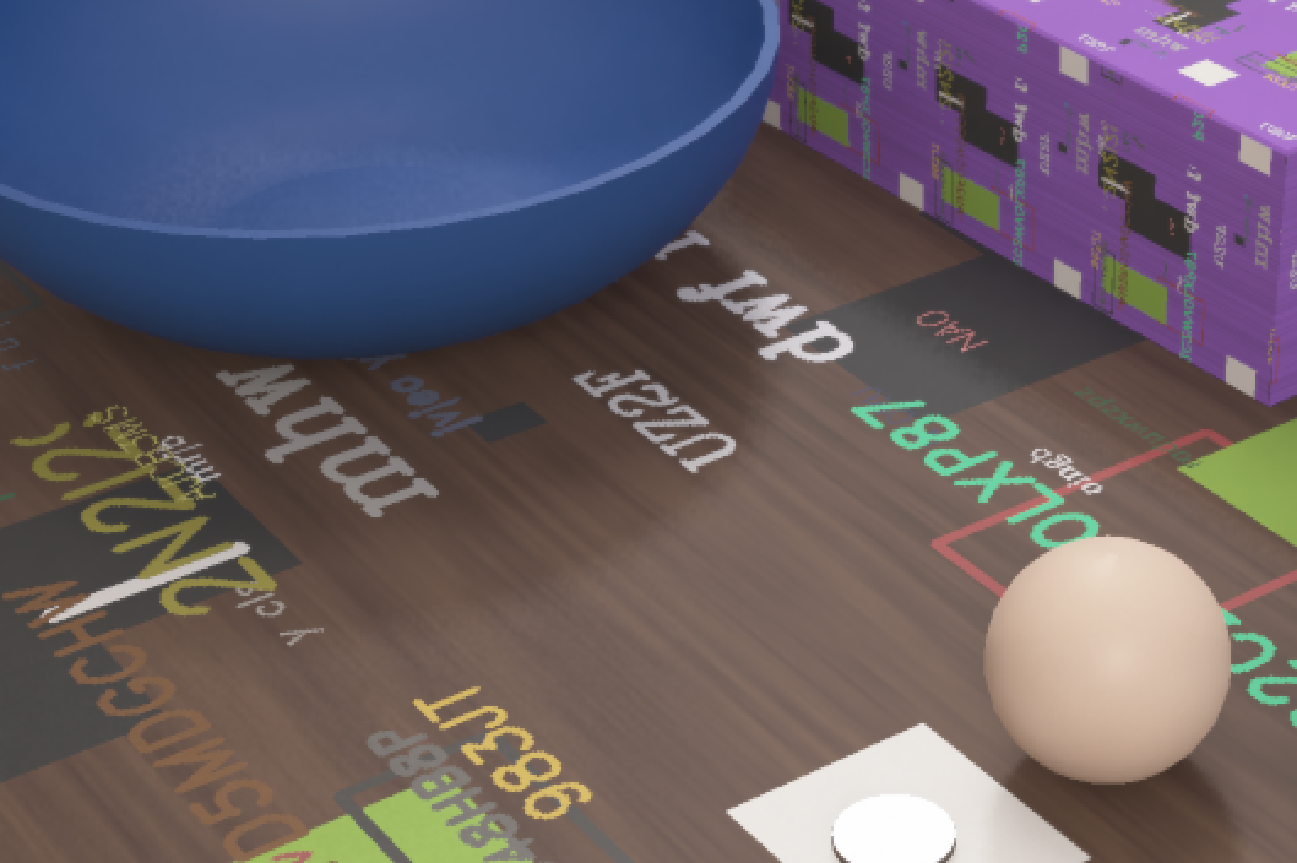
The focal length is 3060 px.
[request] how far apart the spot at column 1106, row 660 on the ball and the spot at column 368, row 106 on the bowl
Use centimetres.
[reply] 28.9 centimeters.
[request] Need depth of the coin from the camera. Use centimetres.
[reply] 48.4 centimeters.
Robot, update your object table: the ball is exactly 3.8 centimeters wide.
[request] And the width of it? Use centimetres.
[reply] 3.8 centimeters.
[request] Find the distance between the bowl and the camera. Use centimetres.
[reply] 68 centimeters.
